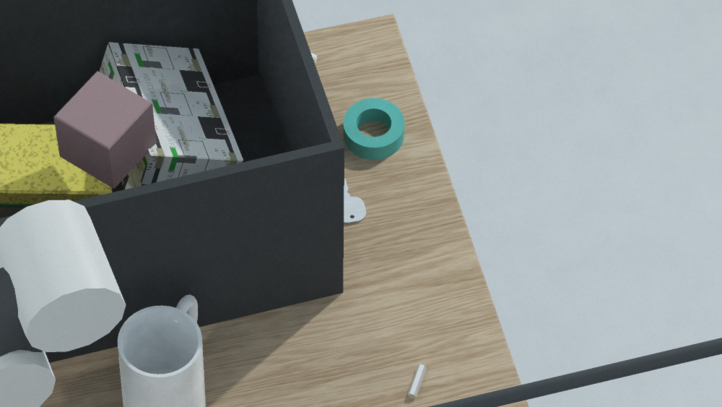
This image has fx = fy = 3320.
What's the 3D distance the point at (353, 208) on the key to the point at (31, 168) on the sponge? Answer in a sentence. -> The 3D distance between the point at (353, 208) on the key and the point at (31, 168) on the sponge comes to 0.3 m.
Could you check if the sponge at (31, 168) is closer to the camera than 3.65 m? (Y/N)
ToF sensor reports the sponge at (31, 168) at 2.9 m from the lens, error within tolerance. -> Y
